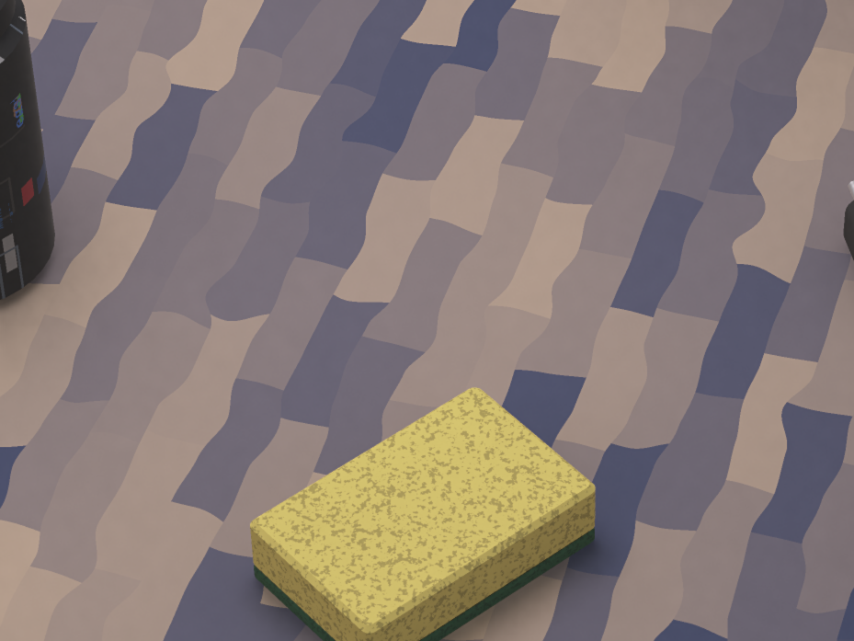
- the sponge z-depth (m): 1.27
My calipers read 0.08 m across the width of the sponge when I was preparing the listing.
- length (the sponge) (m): 0.12
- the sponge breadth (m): 0.08
